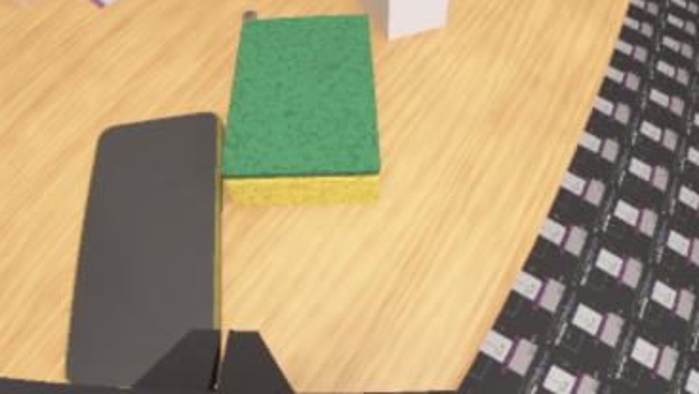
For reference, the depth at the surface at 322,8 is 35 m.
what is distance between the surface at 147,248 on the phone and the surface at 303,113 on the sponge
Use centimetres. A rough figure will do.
10 centimetres.
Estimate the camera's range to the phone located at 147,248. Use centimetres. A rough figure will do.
25 centimetres.
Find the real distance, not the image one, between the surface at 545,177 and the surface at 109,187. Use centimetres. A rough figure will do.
23 centimetres.
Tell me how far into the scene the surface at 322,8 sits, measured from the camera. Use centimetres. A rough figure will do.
About 35 centimetres, going by the photo. Is 35 m a typo?
